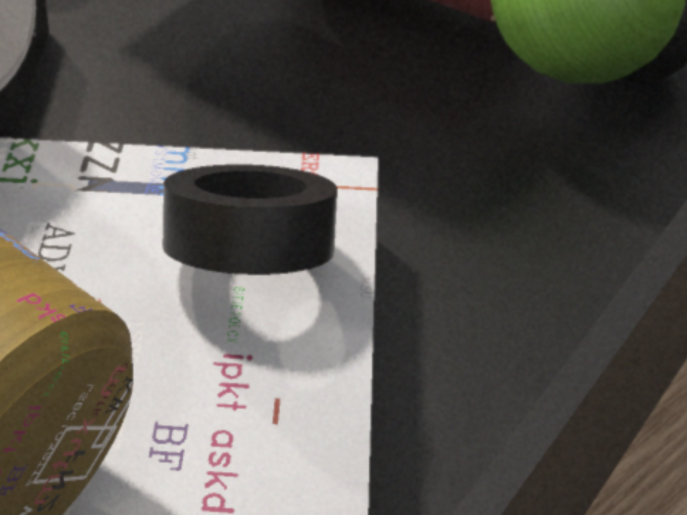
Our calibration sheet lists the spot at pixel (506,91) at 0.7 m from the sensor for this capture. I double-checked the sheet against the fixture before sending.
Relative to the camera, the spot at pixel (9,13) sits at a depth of 0.534 m.
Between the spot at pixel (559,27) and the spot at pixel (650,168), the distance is 0.099 m.
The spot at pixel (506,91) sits 0.7 m from the camera.
